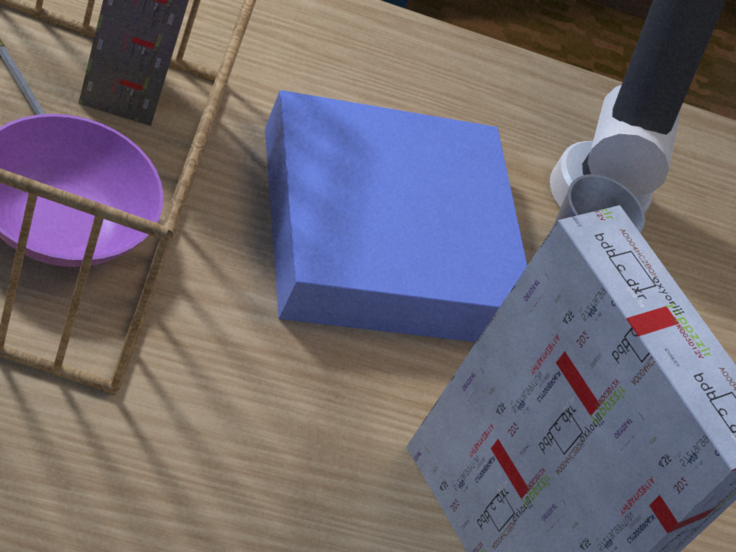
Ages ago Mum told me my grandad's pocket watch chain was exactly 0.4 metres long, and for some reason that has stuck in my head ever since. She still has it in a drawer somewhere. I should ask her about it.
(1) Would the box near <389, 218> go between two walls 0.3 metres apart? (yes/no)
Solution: Yes
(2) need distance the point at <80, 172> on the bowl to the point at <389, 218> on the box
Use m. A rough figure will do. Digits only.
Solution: 0.3
